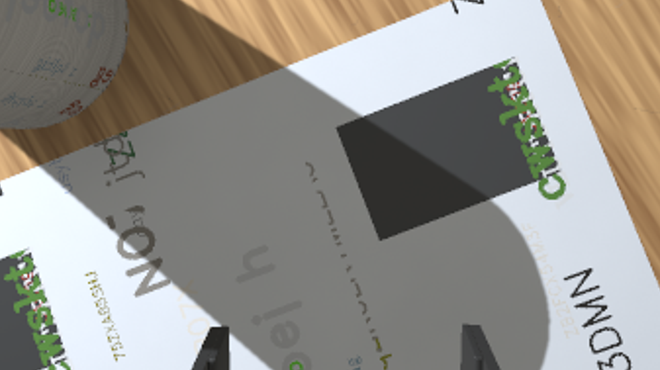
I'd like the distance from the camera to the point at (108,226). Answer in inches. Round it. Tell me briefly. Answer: Measured from the camera, the point at (108,226) is 9 inches away.
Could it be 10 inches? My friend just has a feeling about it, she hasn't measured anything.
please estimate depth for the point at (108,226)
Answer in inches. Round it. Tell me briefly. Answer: The range from the camera to the point at (108,226) is 9 inches.
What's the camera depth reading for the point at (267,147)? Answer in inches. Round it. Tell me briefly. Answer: The distance from the camera to the point at (267,147) is 8 inches.
